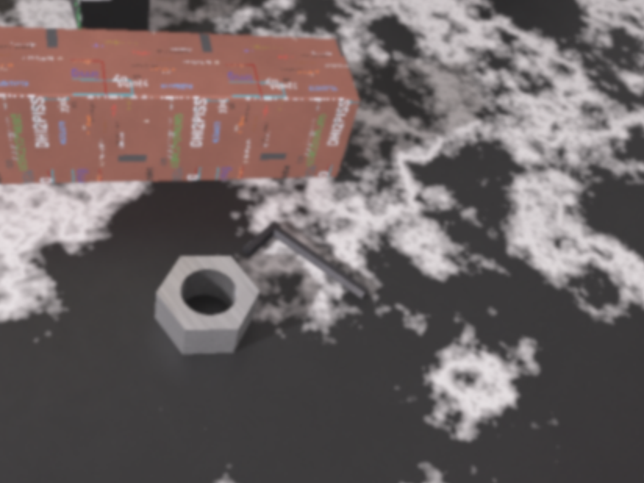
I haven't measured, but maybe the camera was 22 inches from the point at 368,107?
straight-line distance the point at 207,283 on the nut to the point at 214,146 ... 2.4 inches
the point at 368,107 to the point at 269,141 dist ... 3.2 inches
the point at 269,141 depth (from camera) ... 13.3 inches
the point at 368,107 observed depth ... 15.8 inches
